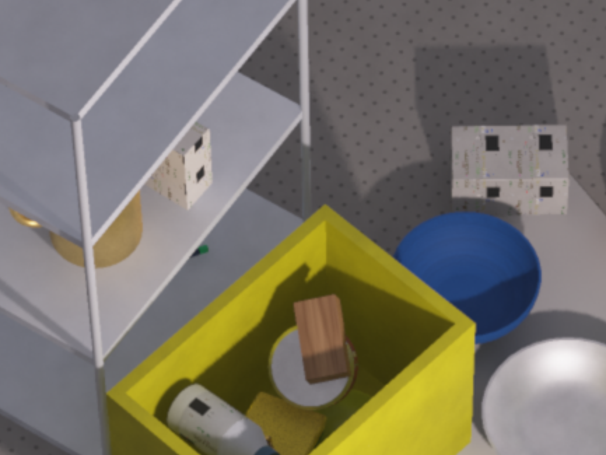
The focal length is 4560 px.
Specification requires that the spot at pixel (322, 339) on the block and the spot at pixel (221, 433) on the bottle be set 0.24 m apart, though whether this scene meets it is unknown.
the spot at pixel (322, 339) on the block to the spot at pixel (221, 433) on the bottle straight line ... 0.14 m
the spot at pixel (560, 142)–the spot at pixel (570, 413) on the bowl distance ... 0.3 m
